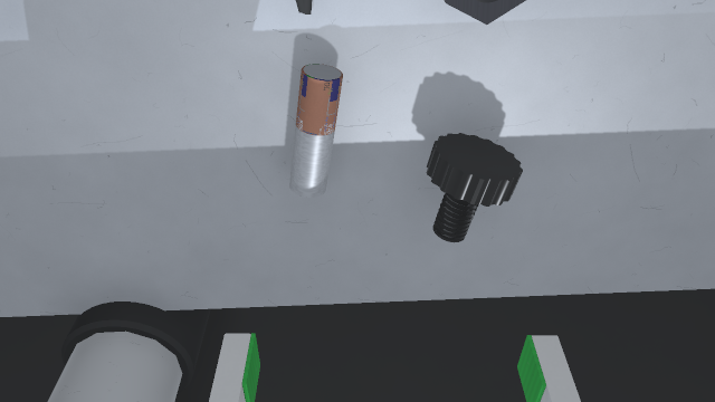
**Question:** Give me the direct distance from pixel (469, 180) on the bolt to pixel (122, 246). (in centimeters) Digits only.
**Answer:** 22.2

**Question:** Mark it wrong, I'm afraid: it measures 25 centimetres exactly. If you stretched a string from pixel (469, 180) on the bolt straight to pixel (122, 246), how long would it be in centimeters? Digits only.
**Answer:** 25

